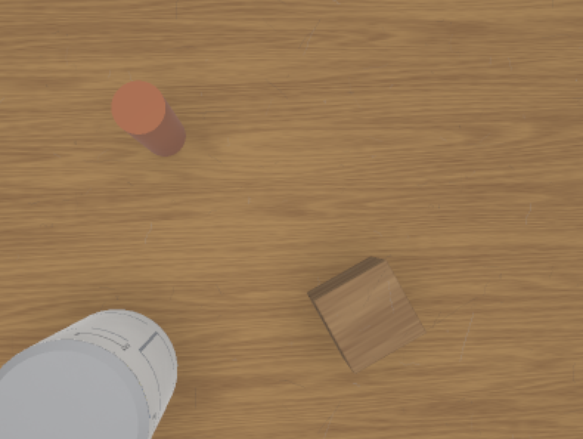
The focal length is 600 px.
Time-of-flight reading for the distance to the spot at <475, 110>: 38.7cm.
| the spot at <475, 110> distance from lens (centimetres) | 38.7 |
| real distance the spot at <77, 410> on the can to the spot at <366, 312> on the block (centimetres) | 15.6 |
